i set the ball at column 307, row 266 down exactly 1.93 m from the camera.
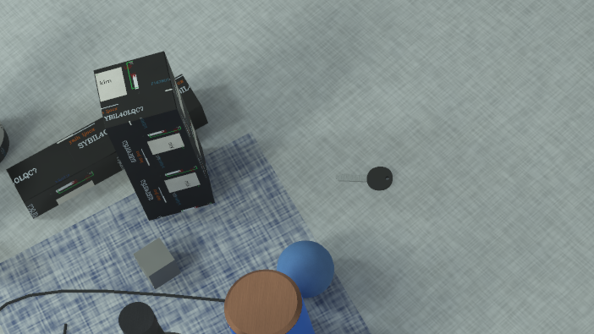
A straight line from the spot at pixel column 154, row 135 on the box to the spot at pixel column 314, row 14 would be 0.33 m long.
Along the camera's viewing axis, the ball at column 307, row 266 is 1.93 m out.
